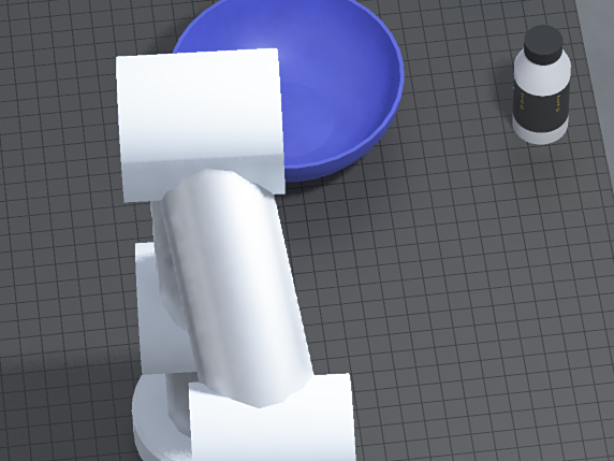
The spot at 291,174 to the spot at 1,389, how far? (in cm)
28
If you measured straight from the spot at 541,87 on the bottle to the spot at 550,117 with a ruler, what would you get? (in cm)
4
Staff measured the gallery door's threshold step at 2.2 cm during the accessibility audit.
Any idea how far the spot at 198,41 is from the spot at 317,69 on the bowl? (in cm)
10
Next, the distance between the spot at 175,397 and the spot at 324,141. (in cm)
32
